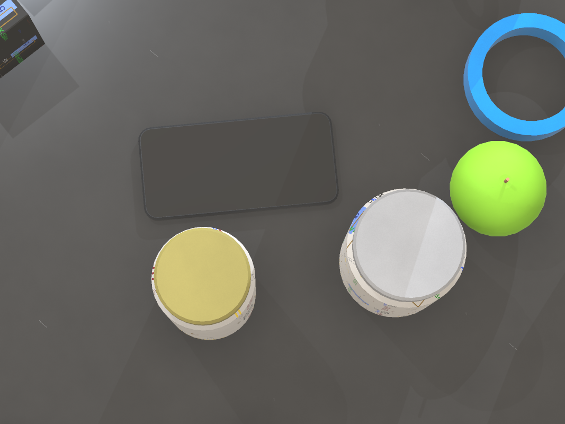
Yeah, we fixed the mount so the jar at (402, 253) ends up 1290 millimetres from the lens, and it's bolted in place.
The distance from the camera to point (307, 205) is 1447 millimetres.
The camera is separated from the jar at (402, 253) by 1290 millimetres.
